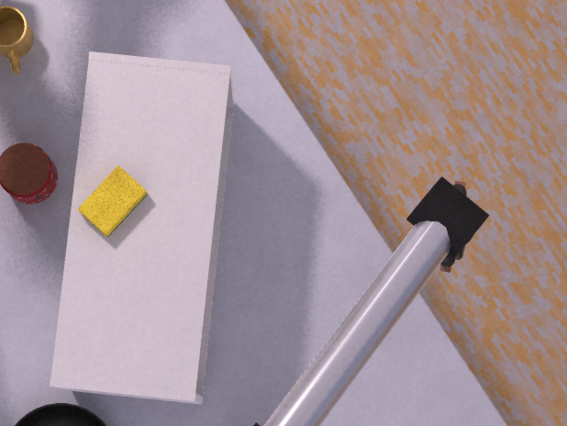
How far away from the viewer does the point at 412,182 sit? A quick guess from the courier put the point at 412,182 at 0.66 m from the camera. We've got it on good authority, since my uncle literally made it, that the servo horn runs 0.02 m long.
3.45 m.
